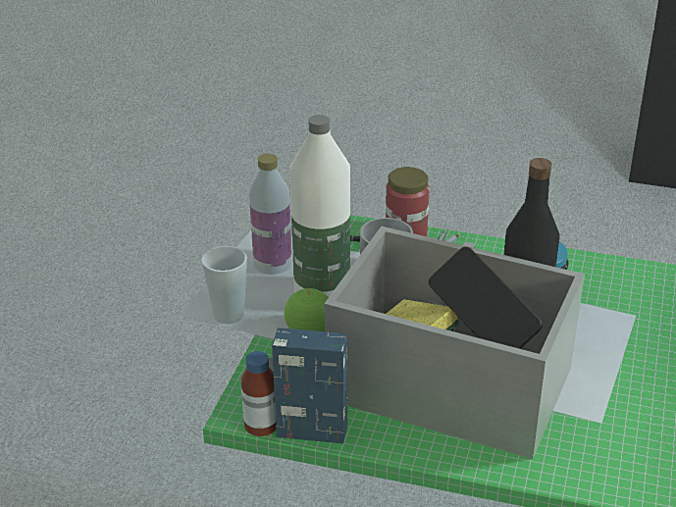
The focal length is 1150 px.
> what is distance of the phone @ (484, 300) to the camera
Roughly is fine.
1.5 m
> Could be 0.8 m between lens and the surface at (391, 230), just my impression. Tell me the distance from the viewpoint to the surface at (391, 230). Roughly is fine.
1.7 m
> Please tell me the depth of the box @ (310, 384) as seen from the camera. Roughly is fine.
1.5 m
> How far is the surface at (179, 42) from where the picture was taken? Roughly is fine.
4.5 m
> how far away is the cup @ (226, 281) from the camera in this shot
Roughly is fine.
1.7 m
